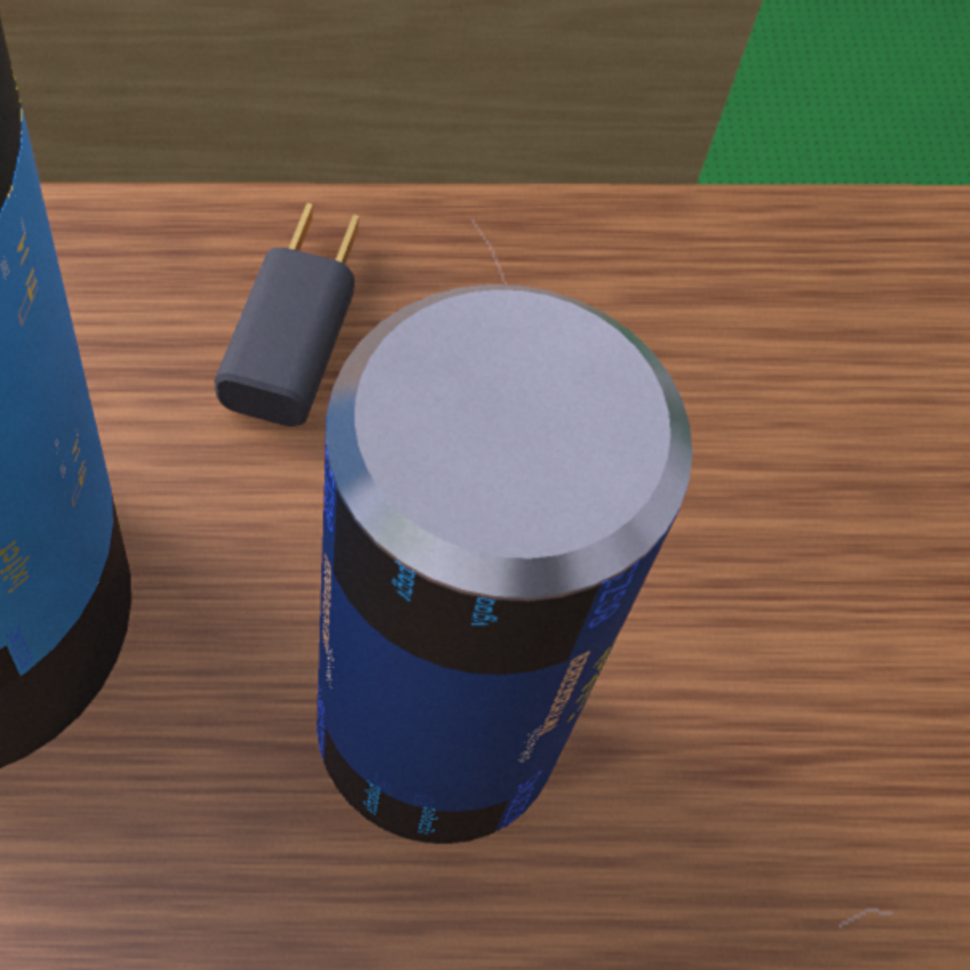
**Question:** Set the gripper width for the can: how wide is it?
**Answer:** Close to 5.2 centimeters.

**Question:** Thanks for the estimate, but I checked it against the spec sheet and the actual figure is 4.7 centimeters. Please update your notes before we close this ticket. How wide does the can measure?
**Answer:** 4.7 centimeters

